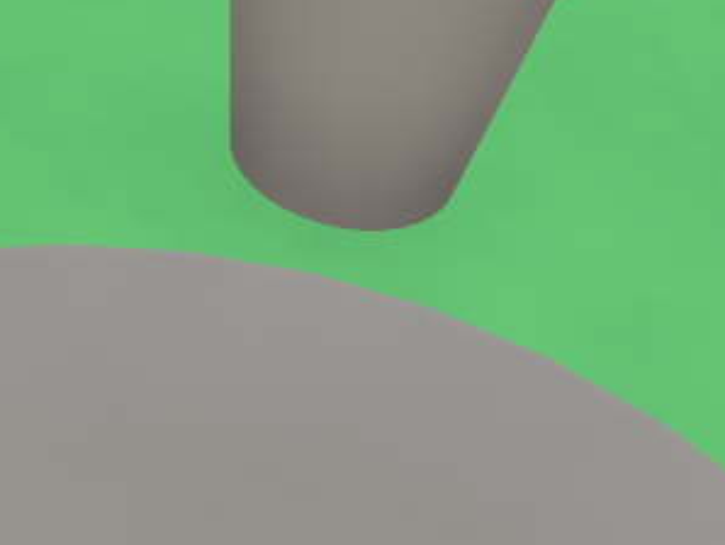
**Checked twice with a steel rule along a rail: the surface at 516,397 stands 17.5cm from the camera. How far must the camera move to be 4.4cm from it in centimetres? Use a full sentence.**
That comes to 13.1cm.

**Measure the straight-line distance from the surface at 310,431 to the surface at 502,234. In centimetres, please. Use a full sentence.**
The vector from the surface at 310,431 to the surface at 502,234 has a length of 7.1cm.

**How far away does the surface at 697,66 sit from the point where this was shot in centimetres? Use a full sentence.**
The camera depth at the surface at 697,66 is 28.7cm.

